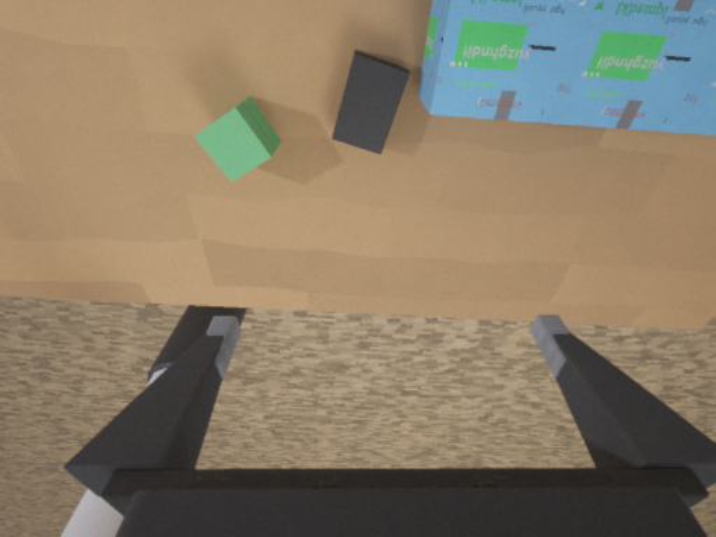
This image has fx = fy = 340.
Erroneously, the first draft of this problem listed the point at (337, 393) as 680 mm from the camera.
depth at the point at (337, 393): 1634 mm
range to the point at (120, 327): 1386 mm
